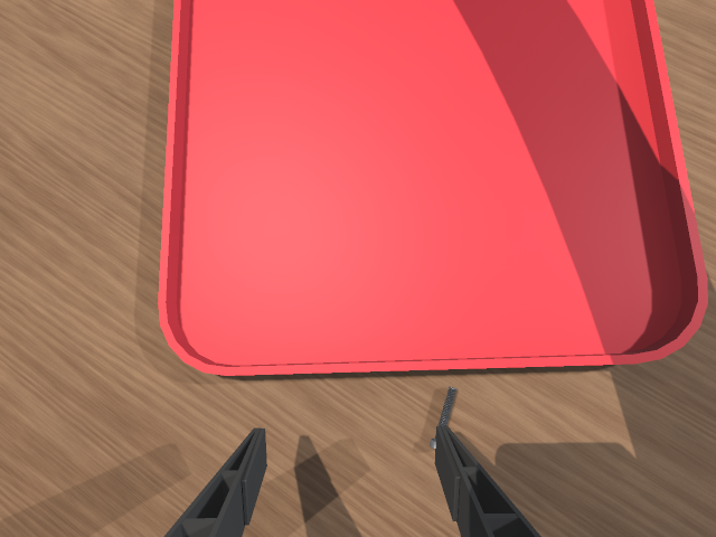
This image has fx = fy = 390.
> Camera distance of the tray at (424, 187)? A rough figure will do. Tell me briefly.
The depth of the tray at (424, 187) is 8 in.
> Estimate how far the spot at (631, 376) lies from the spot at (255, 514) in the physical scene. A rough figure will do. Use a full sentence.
The segment joining the spot at (255, 514) and the spot at (631, 376) has a length of 7 in.
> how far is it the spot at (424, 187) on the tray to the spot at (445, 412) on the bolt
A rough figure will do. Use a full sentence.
Going straight from the spot at (424, 187) on the tray to the spot at (445, 412) on the bolt covers 4 in.
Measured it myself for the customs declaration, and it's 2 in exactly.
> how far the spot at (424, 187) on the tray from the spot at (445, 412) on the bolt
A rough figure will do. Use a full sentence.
A straight line from the spot at (424, 187) on the tray to the spot at (445, 412) on the bolt would be 2 in long.
